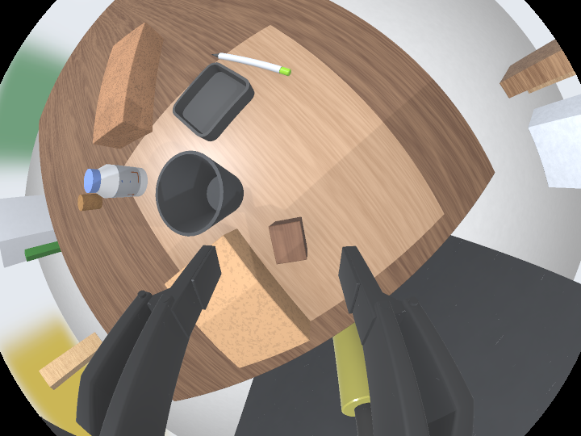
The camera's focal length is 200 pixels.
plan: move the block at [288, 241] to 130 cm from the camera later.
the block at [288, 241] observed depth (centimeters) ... 19
